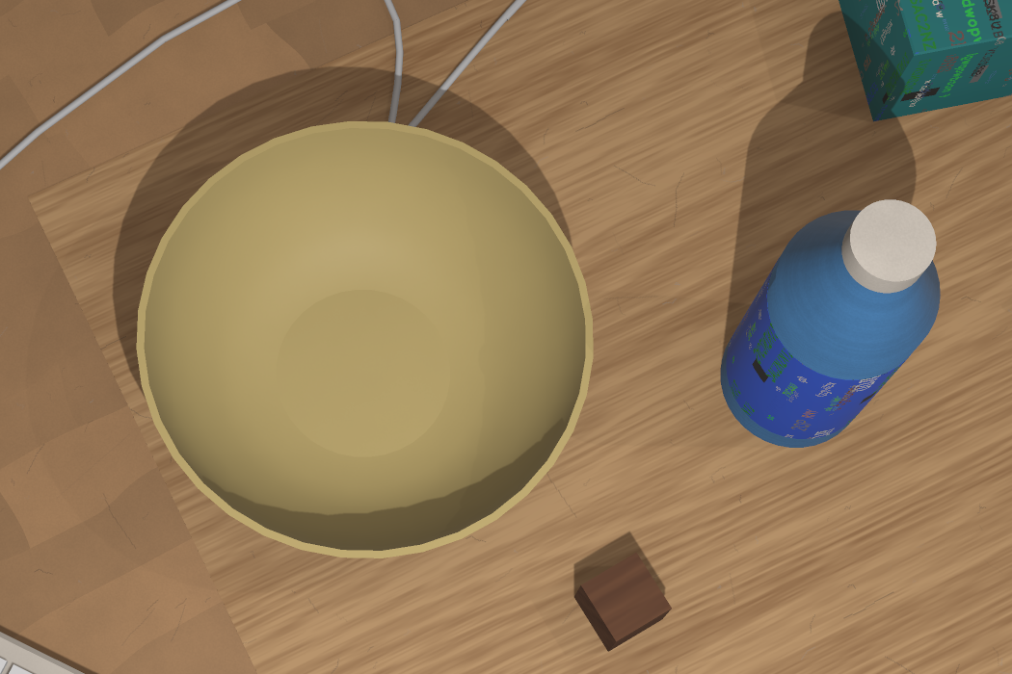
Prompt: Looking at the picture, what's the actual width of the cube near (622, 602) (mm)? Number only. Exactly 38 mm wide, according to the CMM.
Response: 38

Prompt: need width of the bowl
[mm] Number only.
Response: 226

